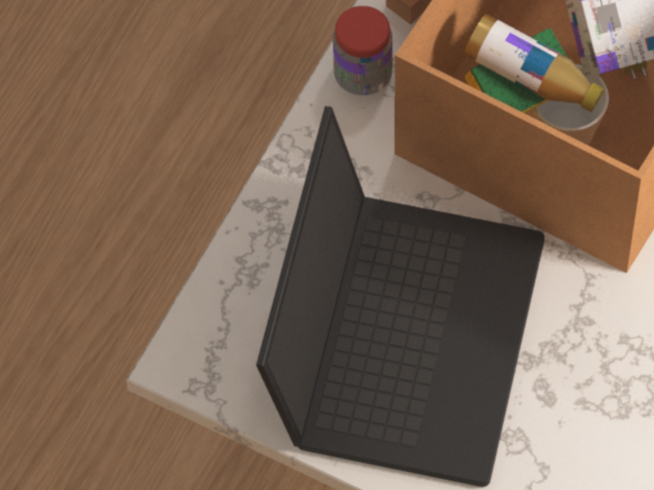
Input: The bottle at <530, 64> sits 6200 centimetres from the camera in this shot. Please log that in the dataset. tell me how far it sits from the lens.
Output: It looks closer to 348 centimetres, so I'd double-check that 6200 centimetres.
